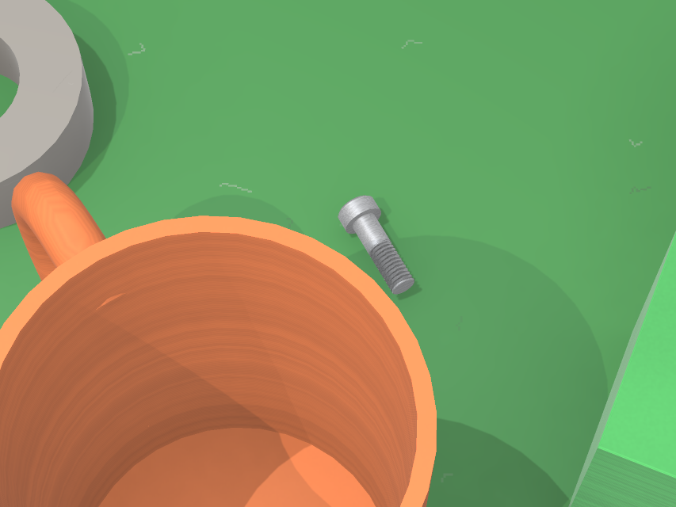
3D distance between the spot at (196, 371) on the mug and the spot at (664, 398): 0.09 metres
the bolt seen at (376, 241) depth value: 0.344 metres
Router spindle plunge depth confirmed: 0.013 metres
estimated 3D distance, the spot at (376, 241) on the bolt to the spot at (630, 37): 0.089 metres
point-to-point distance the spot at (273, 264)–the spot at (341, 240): 0.099 metres
